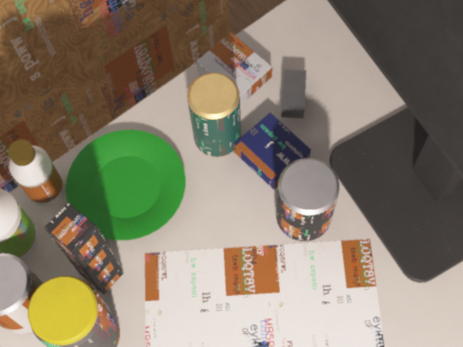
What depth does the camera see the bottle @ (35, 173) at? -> 94.3 centimeters
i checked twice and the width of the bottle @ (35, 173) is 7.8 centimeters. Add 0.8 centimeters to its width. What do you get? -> 8.6 centimeters
